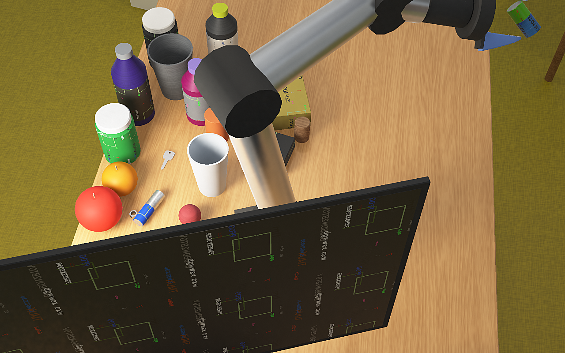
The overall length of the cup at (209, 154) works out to 0.12 m.
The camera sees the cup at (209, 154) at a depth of 1.32 m.
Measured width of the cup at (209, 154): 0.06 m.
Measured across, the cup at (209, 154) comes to 0.06 m.
